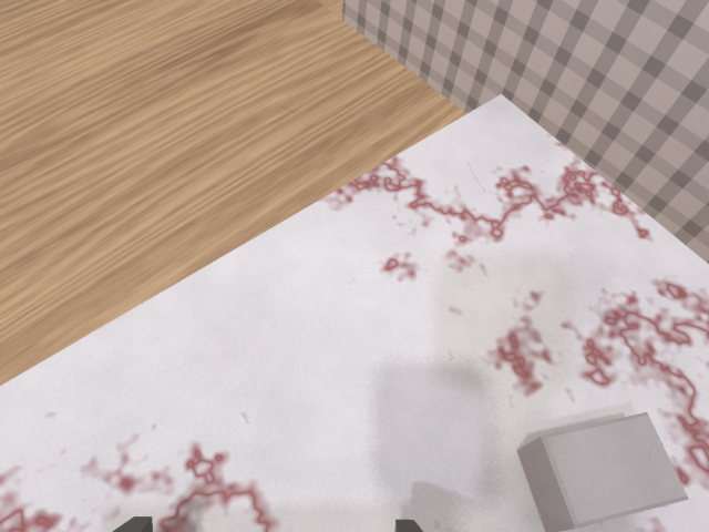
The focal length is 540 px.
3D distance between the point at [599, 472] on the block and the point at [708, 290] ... 0.107 m
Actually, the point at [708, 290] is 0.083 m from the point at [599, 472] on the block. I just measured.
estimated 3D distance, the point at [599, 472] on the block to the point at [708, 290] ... 0.083 m
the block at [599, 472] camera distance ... 0.122 m
